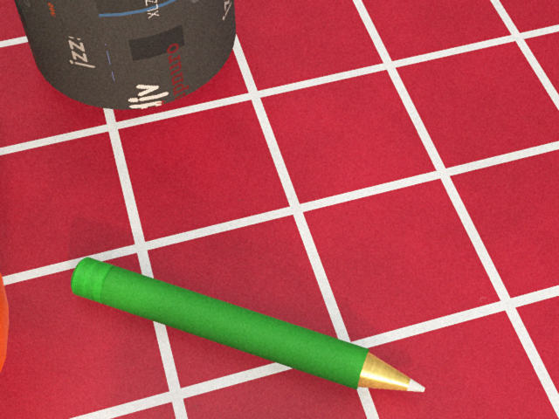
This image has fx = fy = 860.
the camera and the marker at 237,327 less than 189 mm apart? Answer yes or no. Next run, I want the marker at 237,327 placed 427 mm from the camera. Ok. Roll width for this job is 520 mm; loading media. No.
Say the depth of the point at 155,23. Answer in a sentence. The camera is 268 mm from the point at 155,23.
